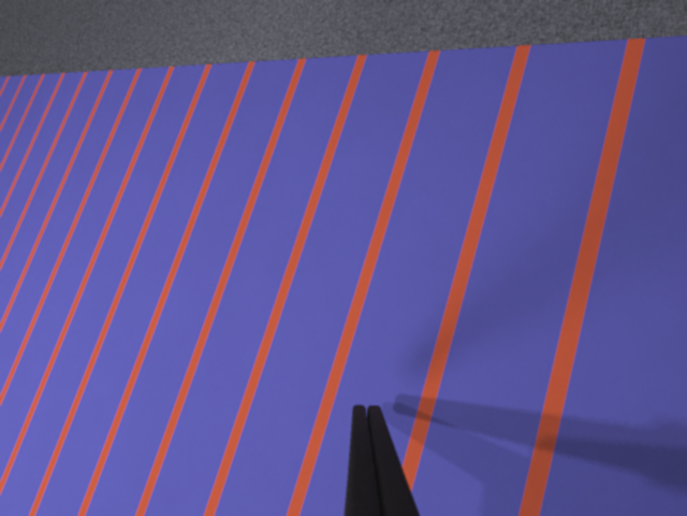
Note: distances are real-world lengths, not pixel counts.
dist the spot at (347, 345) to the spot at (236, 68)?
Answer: 0.225 meters
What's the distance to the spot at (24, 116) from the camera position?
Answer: 0.427 meters
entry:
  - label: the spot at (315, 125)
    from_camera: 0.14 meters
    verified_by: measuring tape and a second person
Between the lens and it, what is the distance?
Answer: 0.14 meters
